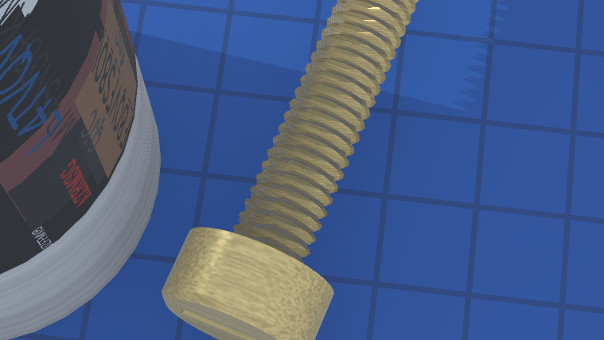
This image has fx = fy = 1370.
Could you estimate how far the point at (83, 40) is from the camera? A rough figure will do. 0.2 m, roughly.
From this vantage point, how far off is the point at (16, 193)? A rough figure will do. Depth: 0.21 m.
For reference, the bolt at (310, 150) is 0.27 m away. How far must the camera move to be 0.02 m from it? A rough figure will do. It works out to 0.25 m.
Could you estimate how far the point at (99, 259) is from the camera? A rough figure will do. 0.27 m.
